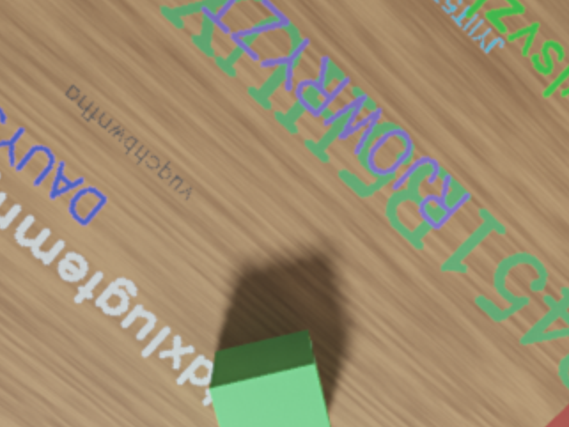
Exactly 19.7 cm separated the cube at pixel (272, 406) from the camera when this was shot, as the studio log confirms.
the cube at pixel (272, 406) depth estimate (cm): 19.7
